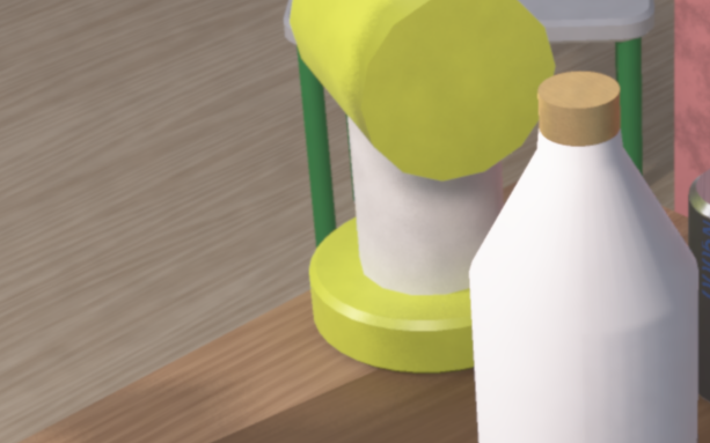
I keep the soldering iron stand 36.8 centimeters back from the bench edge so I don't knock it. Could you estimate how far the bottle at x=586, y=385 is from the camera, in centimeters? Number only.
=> 78.6
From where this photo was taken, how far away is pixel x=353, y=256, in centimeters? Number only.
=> 121.4
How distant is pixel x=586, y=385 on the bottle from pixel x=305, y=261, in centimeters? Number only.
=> 212.7
